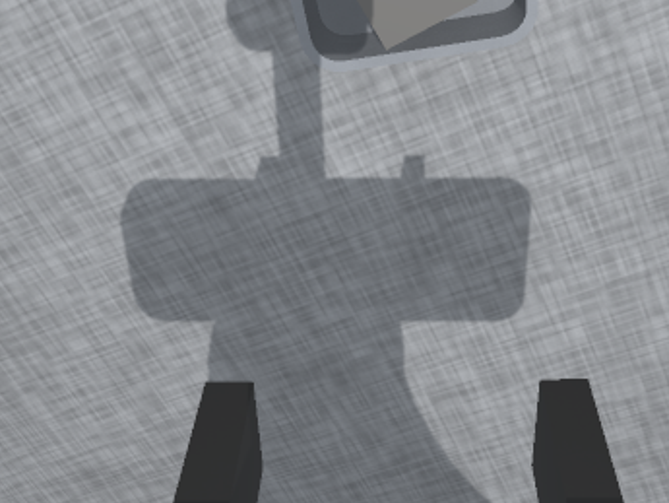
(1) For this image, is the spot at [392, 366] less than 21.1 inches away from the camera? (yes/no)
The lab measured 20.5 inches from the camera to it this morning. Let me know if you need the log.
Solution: Yes
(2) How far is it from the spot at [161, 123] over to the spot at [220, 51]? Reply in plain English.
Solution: 2 inches
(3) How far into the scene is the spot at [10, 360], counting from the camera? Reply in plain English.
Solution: That's 21.4 inches.
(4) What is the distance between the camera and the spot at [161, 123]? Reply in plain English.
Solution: 17.7 inches from the camera.
